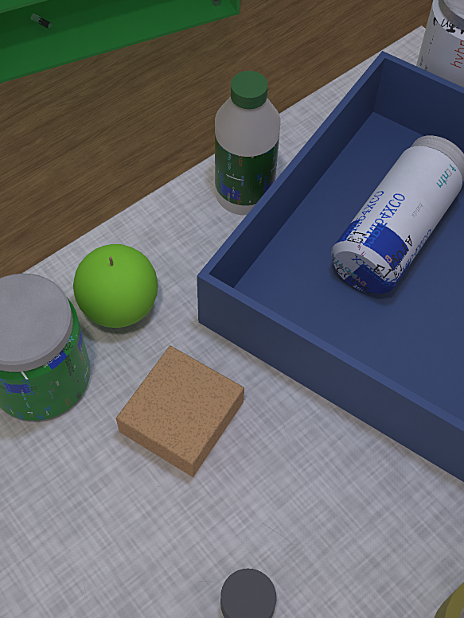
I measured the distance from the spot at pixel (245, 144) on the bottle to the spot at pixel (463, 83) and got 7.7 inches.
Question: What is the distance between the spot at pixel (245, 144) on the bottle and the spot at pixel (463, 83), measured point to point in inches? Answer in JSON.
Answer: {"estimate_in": 7.7}

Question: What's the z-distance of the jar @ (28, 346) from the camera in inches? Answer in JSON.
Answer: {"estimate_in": 21.7}

